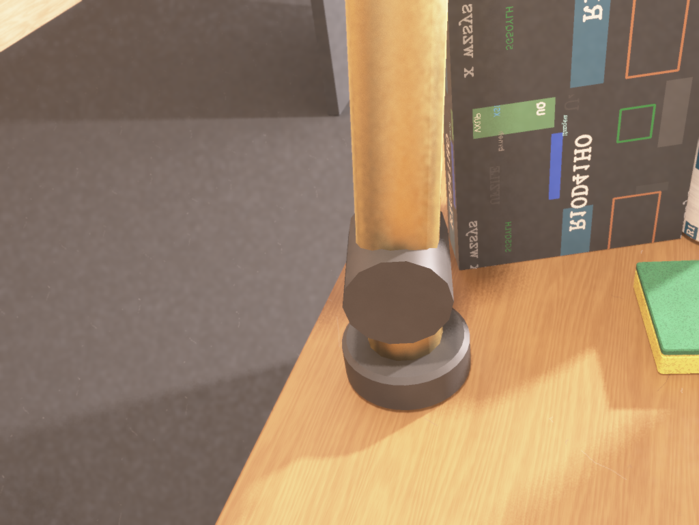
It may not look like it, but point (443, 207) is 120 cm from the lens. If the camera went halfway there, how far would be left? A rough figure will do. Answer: 60 cm
